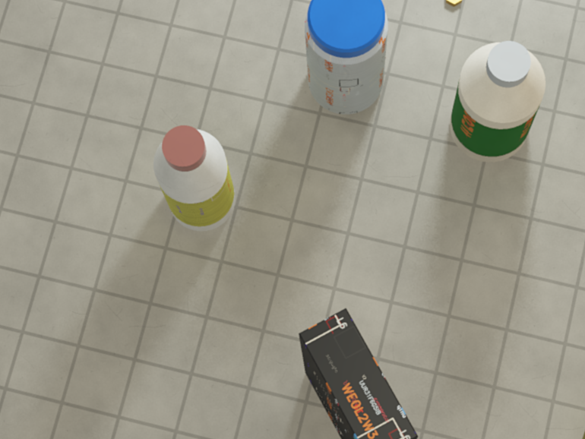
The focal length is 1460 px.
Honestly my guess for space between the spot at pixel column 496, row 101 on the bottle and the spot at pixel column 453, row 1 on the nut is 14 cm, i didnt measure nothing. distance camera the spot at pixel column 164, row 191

105.7 cm.

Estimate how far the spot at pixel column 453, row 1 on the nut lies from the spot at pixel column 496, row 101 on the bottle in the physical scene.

16.5 cm.

